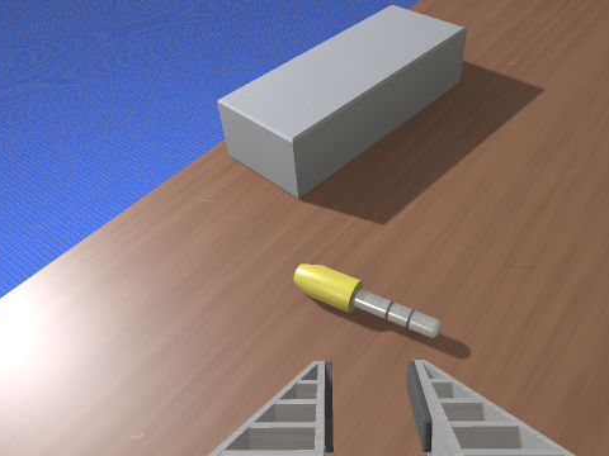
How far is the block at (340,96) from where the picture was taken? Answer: 23 centimetres
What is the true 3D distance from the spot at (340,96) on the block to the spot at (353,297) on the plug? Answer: 9 centimetres
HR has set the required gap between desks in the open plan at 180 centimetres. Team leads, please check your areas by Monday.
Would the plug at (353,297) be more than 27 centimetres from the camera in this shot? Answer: no
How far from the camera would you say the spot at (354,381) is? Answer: 17 centimetres
